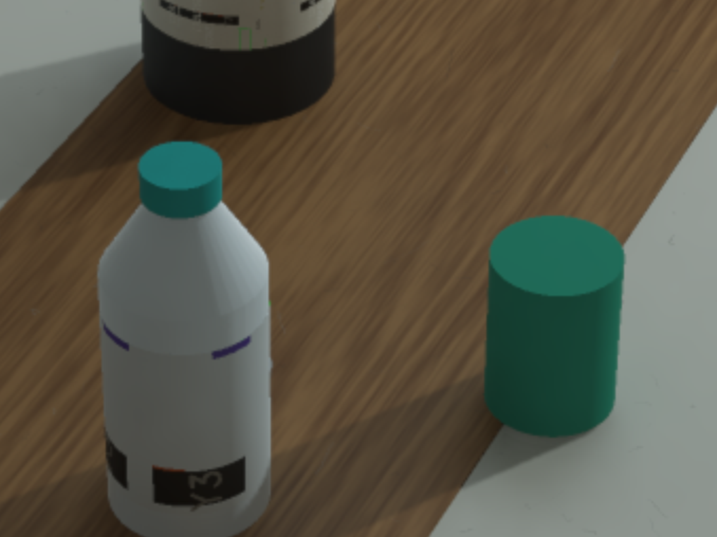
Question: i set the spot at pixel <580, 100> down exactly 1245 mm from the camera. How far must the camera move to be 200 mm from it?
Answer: 1045 mm.

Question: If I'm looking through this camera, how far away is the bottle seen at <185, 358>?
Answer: Approximately 997 mm.

